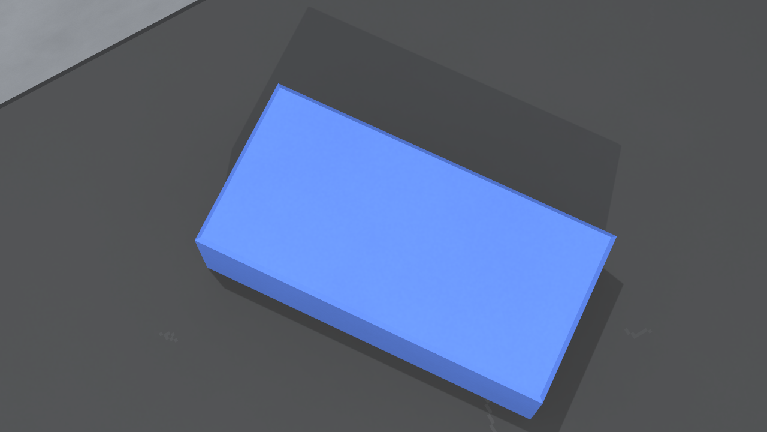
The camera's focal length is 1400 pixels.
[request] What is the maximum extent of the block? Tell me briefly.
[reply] The true length of the block, not its pixel size, is 0.08 m.
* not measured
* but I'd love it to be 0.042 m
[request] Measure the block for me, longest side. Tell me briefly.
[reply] Along its longest axis, the block measures 0.08 m.
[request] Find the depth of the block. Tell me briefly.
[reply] Along the camera's viewing axis, the block is 0.296 m out.
